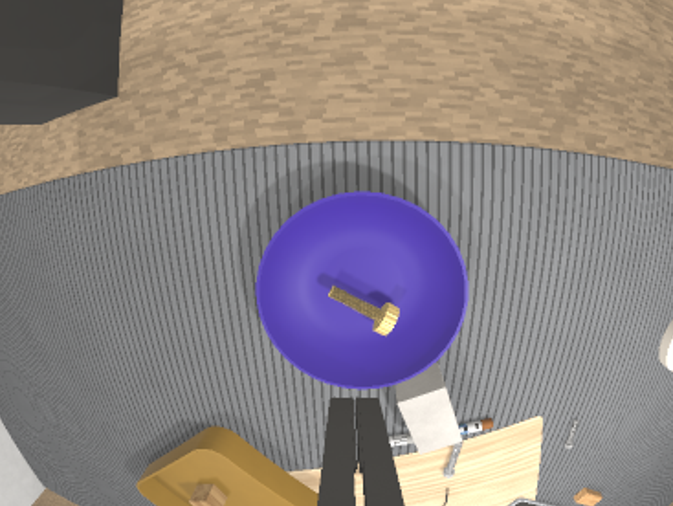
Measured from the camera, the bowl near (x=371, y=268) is 30.9 centimeters away.
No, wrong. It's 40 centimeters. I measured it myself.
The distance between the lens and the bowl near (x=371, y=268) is 40 centimeters.
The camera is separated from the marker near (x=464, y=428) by 44.4 centimeters.
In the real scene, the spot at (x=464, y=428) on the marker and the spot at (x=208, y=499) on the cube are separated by 48.8 centimeters, point to point.
